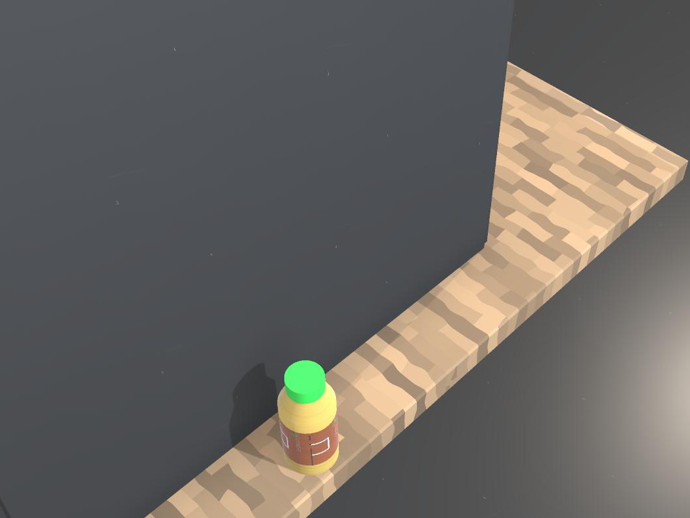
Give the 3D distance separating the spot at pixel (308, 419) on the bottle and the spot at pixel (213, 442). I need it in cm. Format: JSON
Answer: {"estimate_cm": 9}
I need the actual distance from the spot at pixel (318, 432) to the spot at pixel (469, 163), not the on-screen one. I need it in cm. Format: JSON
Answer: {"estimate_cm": 26}
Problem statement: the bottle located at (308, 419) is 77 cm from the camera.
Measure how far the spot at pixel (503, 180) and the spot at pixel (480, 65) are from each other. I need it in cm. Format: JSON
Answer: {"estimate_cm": 26}
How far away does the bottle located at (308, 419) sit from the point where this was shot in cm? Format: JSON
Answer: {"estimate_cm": 77}
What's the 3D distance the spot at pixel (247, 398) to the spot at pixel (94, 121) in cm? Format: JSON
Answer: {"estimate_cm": 33}
